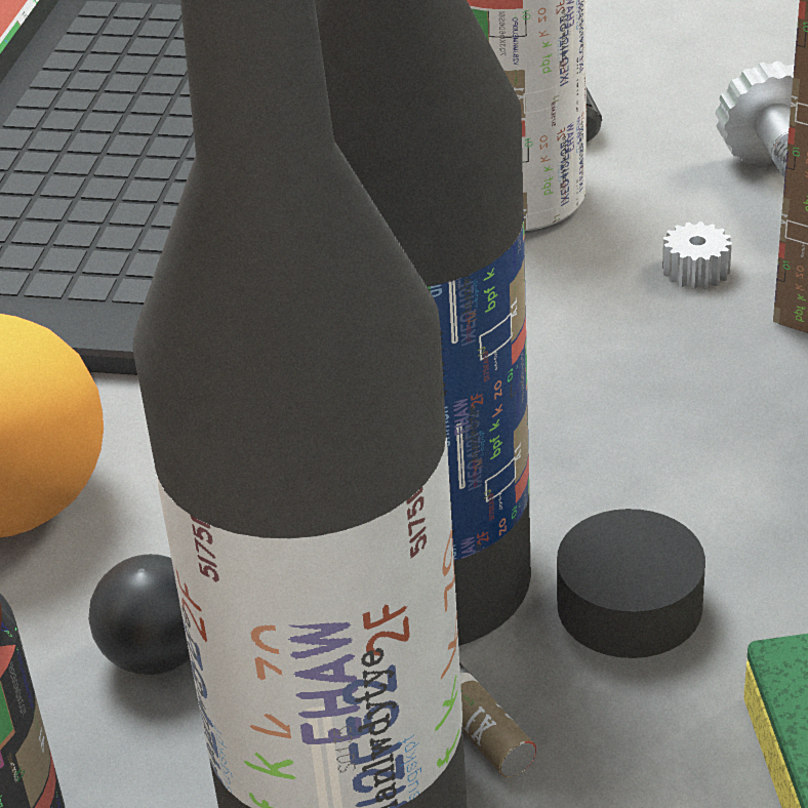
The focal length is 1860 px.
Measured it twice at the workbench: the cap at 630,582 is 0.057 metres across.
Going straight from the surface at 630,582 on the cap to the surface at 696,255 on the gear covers 0.241 metres.
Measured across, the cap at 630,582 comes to 0.057 metres.
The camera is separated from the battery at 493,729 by 0.681 metres.
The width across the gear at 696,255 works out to 0.034 metres.
